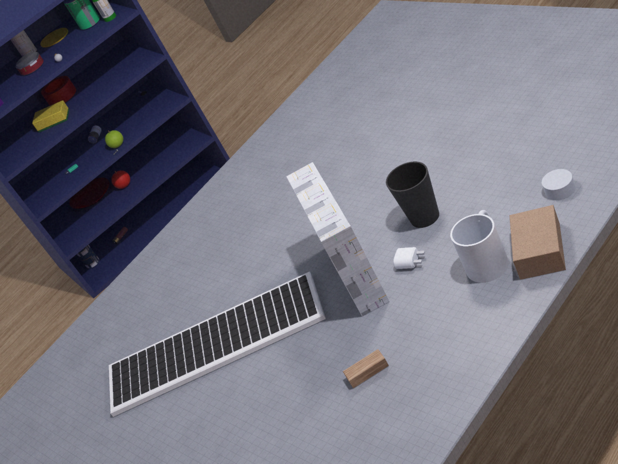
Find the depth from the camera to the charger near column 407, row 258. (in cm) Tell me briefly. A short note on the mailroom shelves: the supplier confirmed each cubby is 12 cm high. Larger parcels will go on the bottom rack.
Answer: Roughly 177 cm from the viewpoint.
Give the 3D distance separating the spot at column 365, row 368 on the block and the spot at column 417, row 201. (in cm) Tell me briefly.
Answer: Around 35 cm, point to point.
